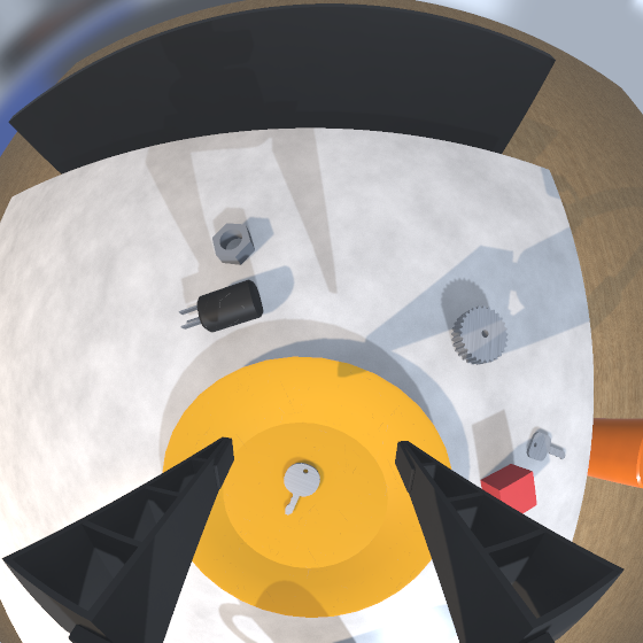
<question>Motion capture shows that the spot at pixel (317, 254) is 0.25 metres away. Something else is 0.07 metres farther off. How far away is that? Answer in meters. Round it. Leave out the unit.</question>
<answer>0.32</answer>
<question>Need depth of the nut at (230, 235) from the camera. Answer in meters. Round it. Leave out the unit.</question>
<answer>0.25</answer>
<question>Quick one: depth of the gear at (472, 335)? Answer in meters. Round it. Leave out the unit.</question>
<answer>0.21</answer>
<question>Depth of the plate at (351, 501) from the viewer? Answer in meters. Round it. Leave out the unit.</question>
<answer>0.2</answer>
